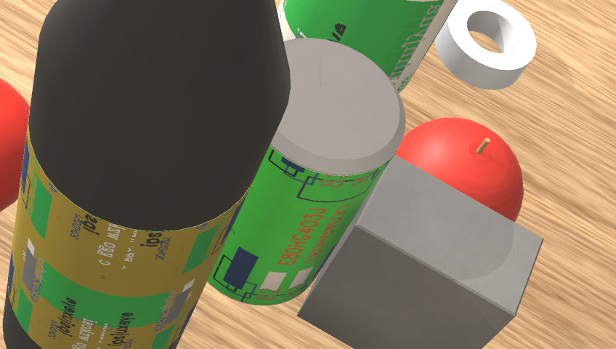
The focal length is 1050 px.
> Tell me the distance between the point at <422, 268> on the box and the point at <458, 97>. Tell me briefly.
Estimated: 196 millimeters.
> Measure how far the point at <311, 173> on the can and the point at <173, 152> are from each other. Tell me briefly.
~112 millimeters
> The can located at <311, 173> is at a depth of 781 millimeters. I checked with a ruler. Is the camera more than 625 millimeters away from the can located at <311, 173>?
Yep.
